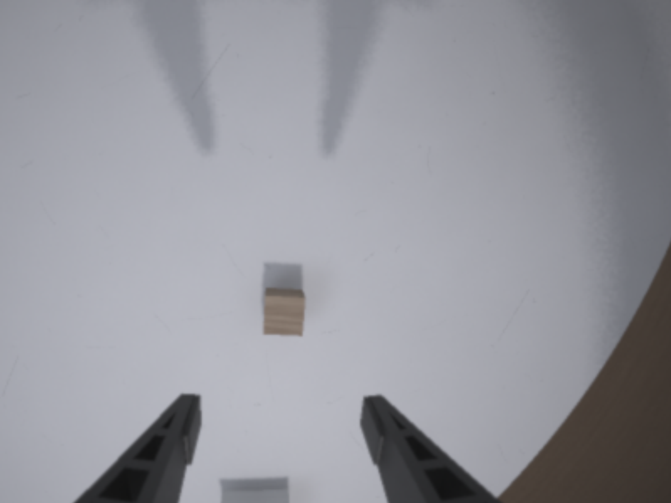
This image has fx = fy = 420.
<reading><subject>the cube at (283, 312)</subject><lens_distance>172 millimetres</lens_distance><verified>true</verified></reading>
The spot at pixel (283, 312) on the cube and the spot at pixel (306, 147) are 73 millimetres apart.
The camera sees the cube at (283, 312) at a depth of 172 millimetres.
